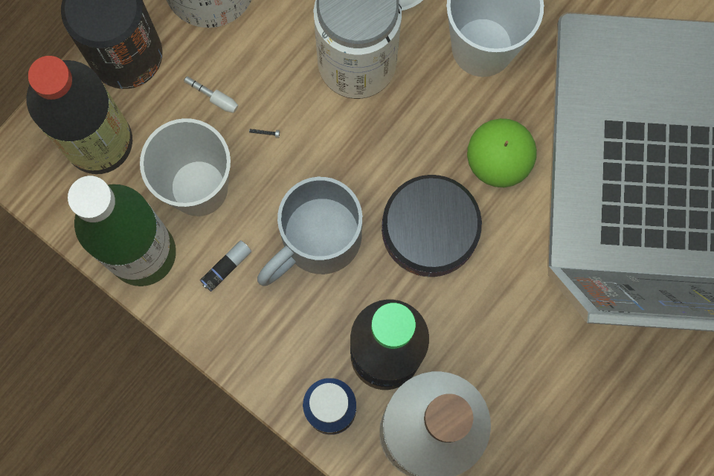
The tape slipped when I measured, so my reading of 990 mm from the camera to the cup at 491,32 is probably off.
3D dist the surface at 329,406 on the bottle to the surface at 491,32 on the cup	383 mm
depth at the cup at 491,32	1174 mm
